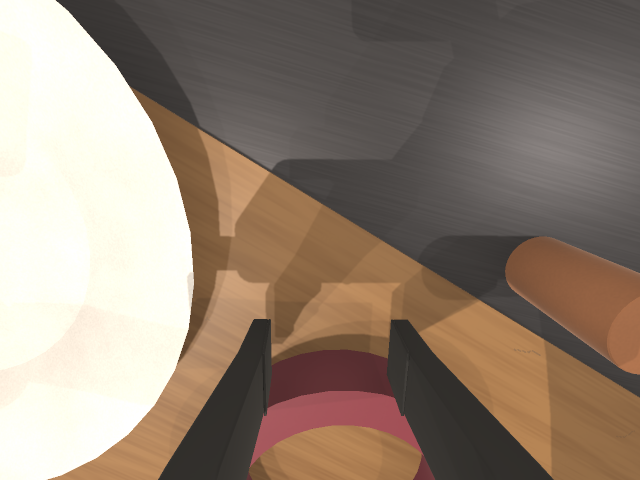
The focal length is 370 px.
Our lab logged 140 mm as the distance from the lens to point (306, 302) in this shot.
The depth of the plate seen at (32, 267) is 126 mm.
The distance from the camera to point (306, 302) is 140 mm.
